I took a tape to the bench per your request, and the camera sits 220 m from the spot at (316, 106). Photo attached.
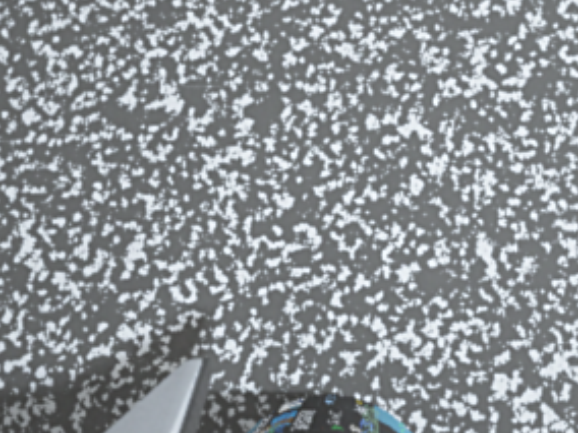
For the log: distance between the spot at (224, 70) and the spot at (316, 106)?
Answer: 39 mm
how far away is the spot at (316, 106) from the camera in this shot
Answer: 220 m can't be right. It looks like about 222 mm.
